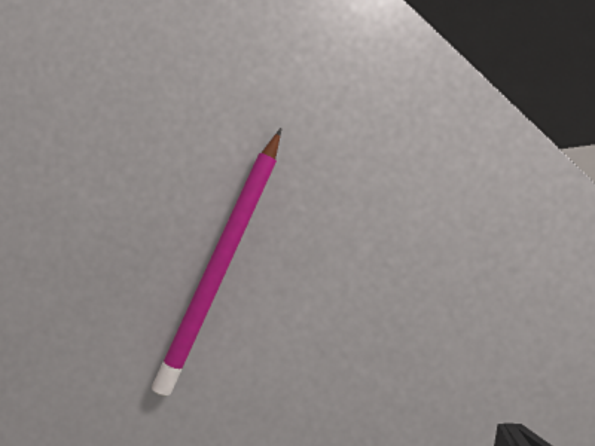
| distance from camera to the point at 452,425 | 26.5 centimetres. |
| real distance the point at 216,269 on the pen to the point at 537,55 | 67.5 centimetres. |
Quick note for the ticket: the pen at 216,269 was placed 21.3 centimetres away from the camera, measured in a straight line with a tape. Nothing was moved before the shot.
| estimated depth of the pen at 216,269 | 21.3 centimetres. |
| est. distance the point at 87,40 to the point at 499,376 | 30.2 centimetres. |
